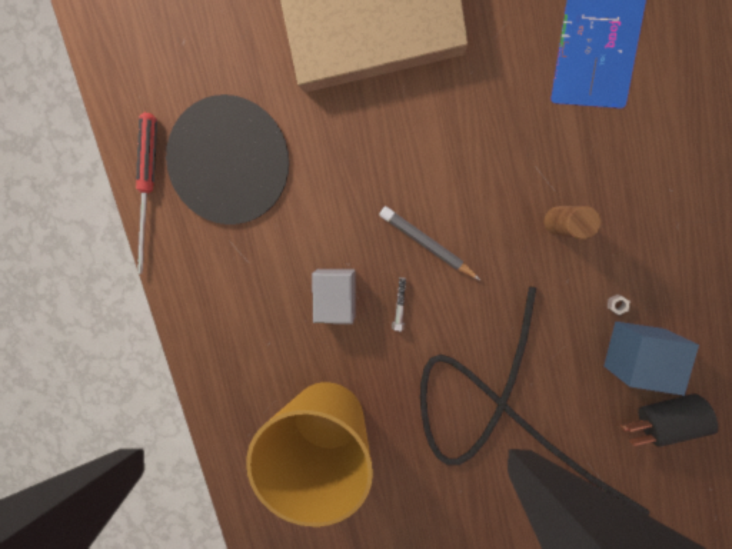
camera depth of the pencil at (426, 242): 327 millimeters
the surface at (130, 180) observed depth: 349 millimeters
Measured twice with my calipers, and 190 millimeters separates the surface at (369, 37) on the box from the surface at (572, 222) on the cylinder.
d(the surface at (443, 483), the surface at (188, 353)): 255 millimeters
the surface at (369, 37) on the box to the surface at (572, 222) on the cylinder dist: 190 millimeters
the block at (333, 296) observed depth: 320 millimeters
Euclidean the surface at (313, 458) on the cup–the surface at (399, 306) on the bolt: 151 millimeters
